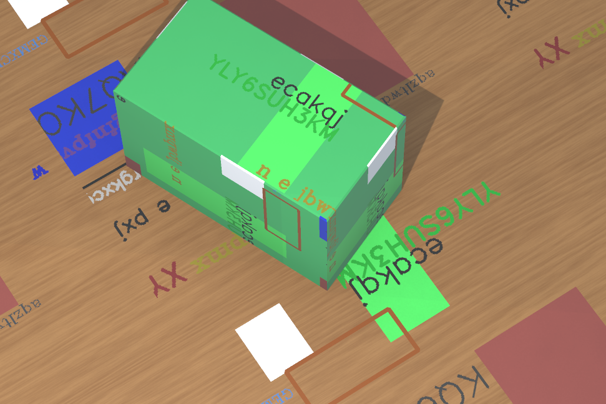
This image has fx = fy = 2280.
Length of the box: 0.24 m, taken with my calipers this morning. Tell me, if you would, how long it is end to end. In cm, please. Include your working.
True size = 24.0 cm (your figure)
There's nothing to calculate: the length is 24.0 cm.
